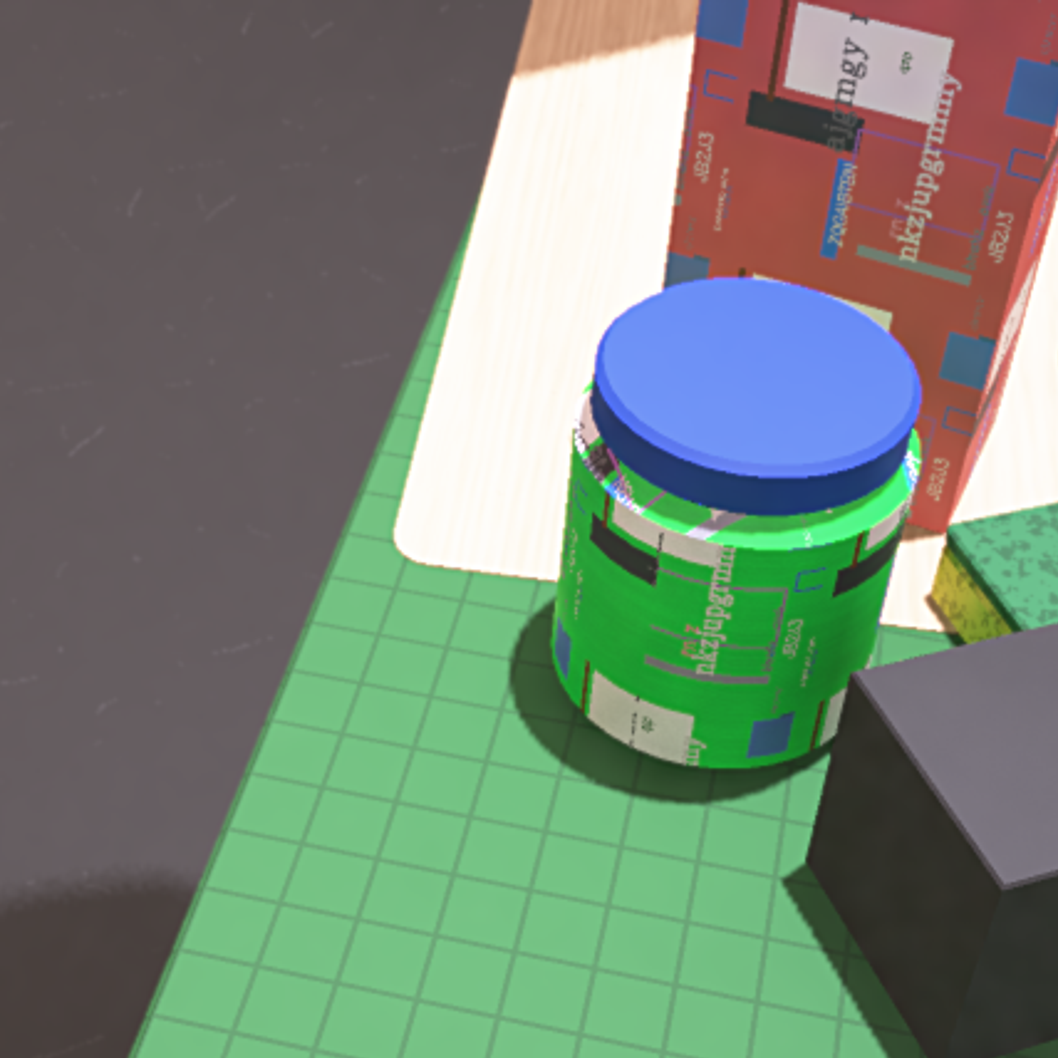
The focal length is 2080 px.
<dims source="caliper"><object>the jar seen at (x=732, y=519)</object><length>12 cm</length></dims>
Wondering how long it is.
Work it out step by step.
Real size = 12.0 cm (your figure)
So the length is 12.0 cm.
